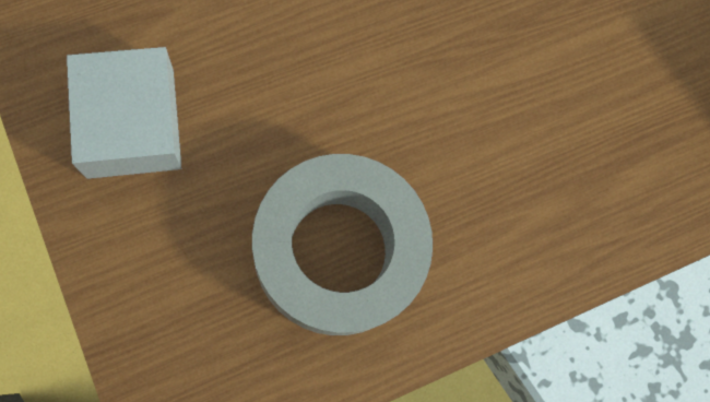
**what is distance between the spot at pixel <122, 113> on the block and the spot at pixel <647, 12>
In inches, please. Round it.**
8

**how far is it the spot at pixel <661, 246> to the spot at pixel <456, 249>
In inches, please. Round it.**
3

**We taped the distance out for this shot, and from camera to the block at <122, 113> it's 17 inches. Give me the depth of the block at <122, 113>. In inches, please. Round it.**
17

